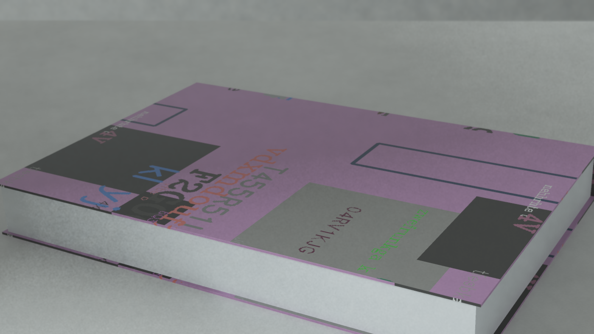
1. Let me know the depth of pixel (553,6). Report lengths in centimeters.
358.6
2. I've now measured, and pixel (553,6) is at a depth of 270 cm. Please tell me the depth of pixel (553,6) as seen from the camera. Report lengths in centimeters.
270
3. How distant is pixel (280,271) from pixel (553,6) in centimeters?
259.9
